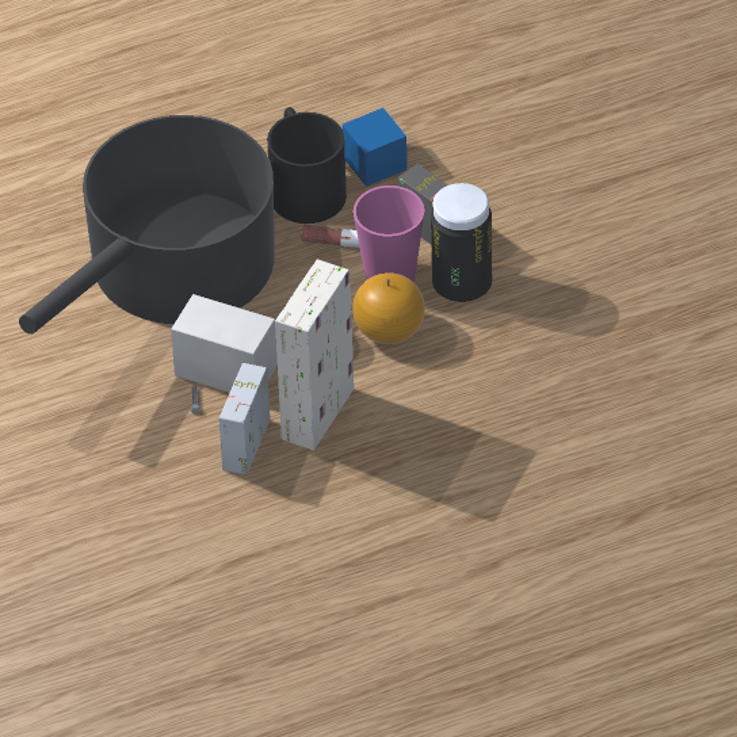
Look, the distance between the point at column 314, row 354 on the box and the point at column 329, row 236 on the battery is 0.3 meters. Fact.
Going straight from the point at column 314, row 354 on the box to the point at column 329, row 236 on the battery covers 0.3 meters.
